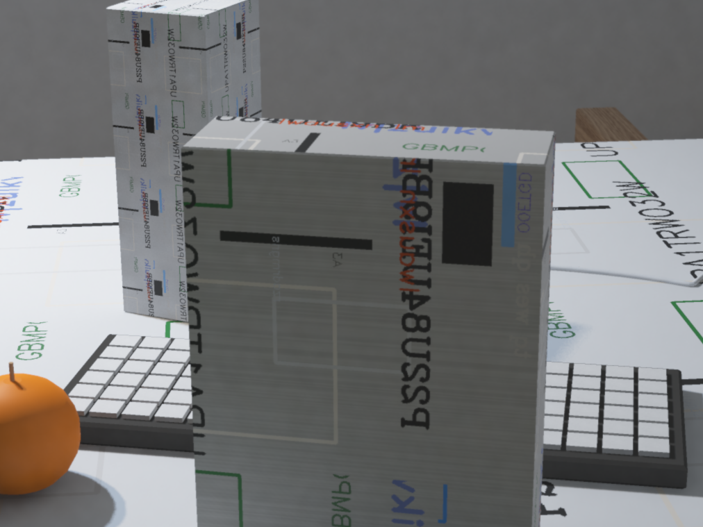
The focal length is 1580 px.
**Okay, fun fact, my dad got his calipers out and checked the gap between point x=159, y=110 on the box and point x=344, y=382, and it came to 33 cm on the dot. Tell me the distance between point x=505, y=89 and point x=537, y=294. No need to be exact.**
It comes to 373 cm.

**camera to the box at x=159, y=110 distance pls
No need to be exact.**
Depth: 95 cm.

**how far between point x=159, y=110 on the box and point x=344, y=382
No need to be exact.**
33 cm, as you mentioned.

